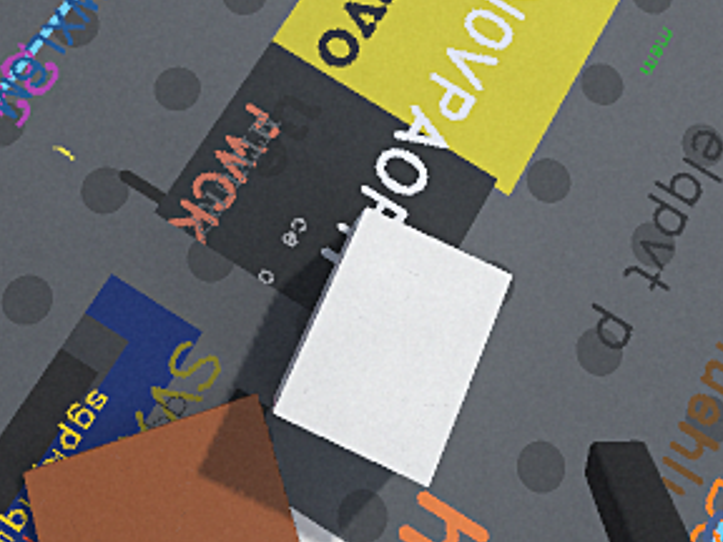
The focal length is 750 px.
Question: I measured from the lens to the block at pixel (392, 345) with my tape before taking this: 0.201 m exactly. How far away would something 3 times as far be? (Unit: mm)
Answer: 603

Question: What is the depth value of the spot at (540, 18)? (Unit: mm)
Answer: 247

